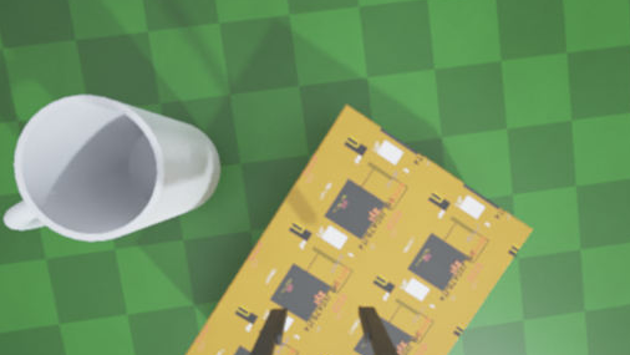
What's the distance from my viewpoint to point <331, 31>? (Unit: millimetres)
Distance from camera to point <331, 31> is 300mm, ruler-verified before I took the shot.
300mm
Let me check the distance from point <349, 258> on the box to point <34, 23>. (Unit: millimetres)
349mm
